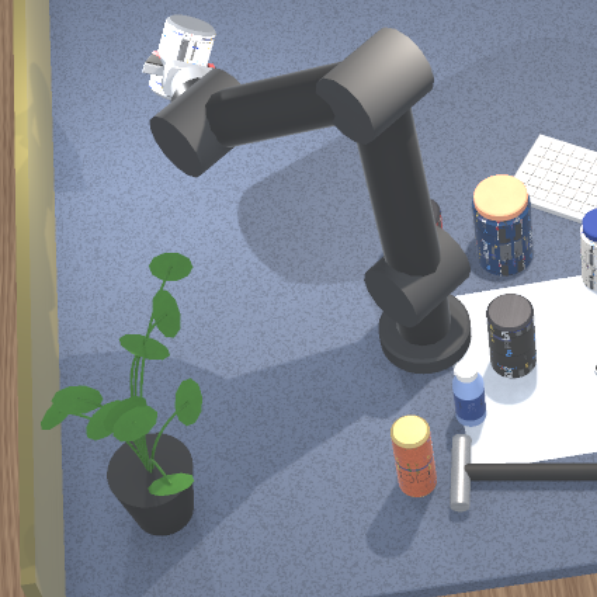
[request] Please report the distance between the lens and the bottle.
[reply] roughly 2.73 m
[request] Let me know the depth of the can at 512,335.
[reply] roughly 2.74 m
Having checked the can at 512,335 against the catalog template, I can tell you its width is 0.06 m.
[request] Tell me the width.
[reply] 0.06 m
